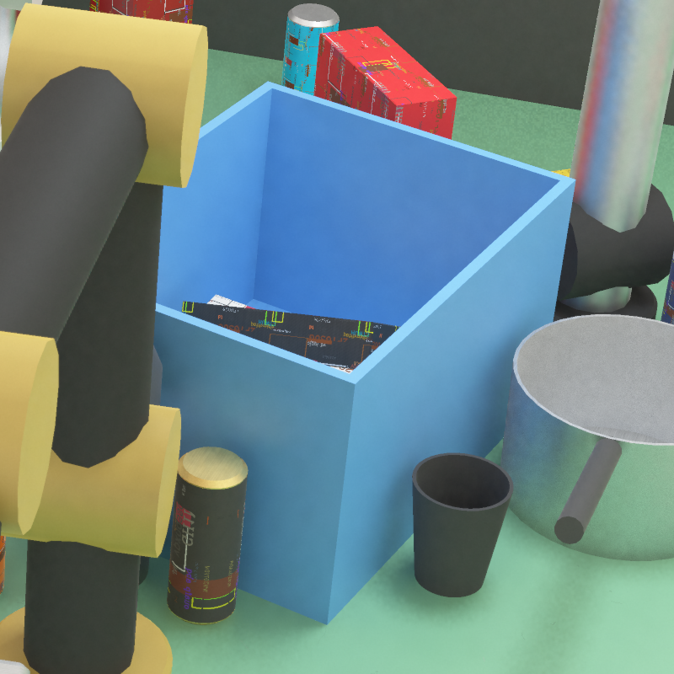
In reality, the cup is 0.07 m wide.
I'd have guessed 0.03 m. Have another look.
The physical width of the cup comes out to 0.07 m.
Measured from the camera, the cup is 1.95 m away.
